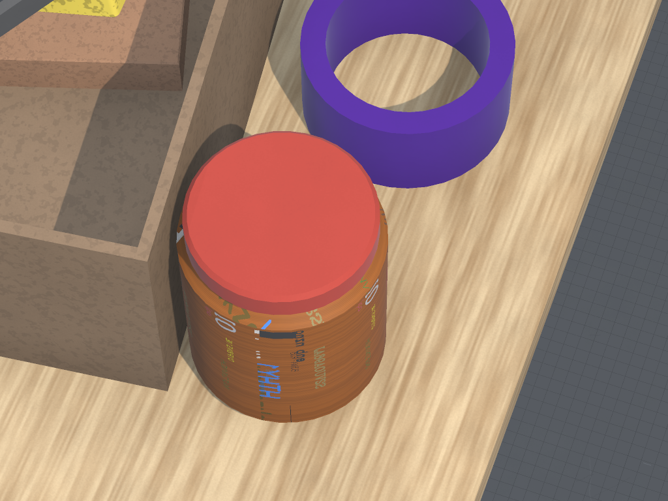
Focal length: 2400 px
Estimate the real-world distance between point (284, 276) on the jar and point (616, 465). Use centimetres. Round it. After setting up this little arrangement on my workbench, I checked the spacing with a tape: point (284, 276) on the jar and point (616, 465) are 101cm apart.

101cm

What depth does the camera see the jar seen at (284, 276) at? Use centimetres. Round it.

~94cm

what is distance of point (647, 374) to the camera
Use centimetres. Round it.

~194cm

